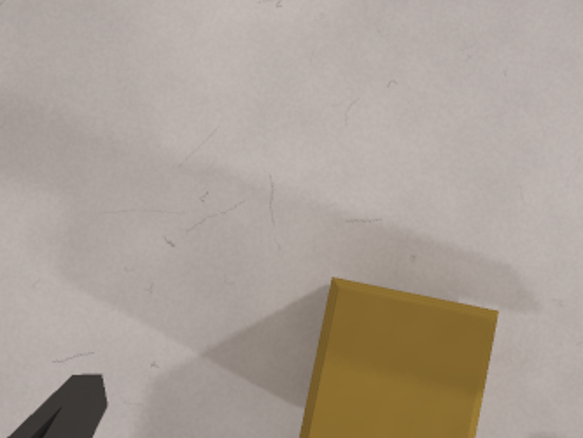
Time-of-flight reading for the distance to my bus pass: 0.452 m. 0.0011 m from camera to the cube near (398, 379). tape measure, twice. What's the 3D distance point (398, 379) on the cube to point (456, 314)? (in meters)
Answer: ~0.013 m
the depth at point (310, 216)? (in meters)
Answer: 0.129 m.
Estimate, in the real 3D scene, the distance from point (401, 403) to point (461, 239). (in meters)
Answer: That's roughly 0.041 m.
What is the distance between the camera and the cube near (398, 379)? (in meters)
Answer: It looks closer to 0.098 m, so I'd double-check that 0.0011 m.
